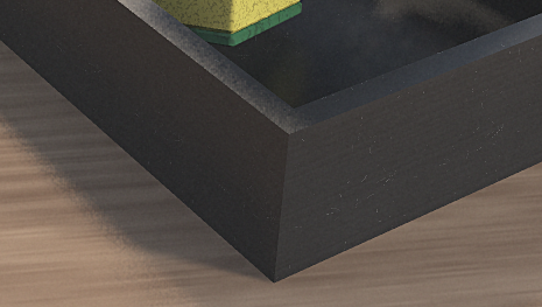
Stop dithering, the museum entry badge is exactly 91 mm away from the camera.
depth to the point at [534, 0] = 838 mm
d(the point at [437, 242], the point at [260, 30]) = 147 mm
